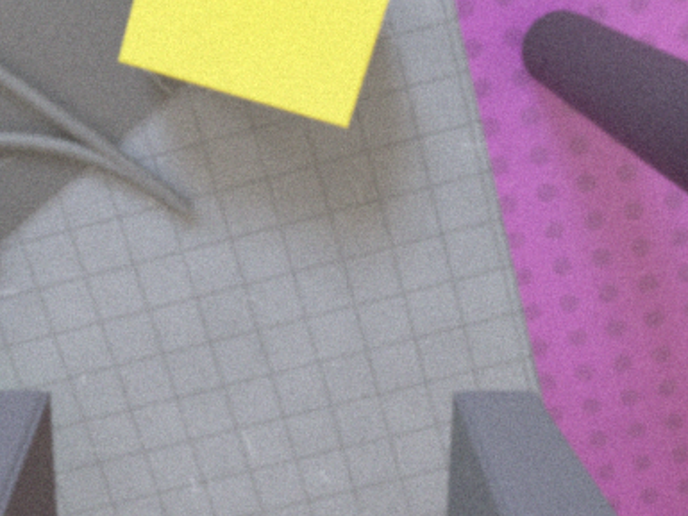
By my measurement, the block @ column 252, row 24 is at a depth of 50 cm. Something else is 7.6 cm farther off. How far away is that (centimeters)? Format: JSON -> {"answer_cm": 57.6}
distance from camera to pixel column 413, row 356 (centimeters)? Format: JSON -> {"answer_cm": 63}
